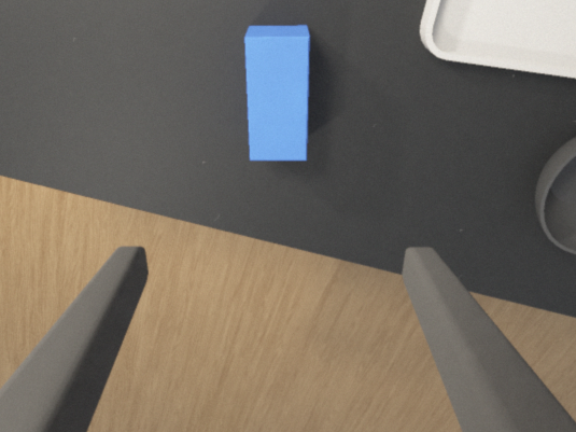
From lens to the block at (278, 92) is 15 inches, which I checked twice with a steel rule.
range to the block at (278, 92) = 15 inches
